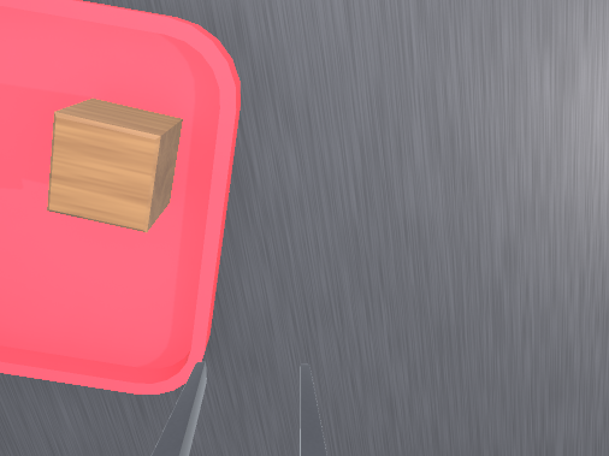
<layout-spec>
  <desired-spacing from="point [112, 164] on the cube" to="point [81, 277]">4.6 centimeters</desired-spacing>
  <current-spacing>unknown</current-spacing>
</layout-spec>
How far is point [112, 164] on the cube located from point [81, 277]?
Somewhere around 8.5 centimeters.

